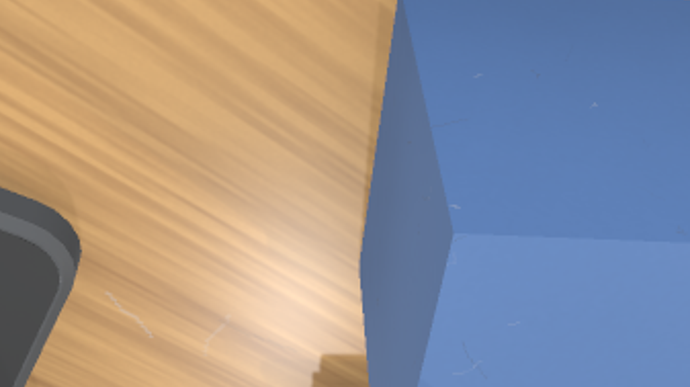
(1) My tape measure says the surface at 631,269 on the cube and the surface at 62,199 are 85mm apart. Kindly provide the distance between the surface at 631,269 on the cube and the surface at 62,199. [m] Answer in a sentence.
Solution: The segment joining the surface at 631,269 on the cube and the surface at 62,199 has a length of 0.085 m.
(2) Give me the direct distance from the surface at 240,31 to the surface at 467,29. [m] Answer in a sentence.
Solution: Between the surface at 240,31 and the surface at 467,29, the distance is 0.03 m.
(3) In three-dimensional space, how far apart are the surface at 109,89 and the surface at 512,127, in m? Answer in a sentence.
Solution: In the real scene, the surface at 109,89 and the surface at 512,127 are separated by 0.058 m, point to point.
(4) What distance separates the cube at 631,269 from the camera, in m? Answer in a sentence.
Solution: The camera is separated from the cube at 631,269 by 0.075 m.
